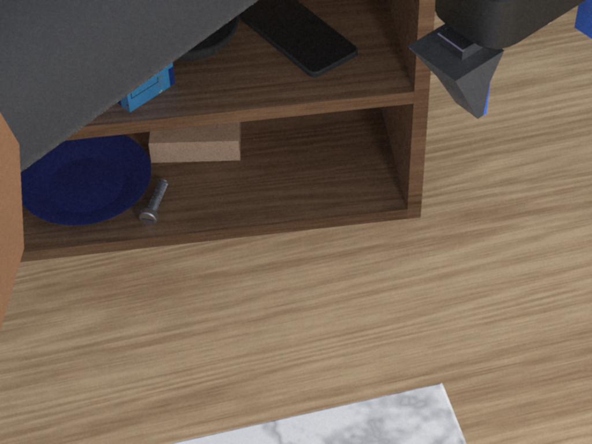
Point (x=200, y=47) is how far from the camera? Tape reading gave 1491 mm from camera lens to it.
1491 mm

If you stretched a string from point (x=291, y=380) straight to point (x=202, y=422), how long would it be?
111 mm

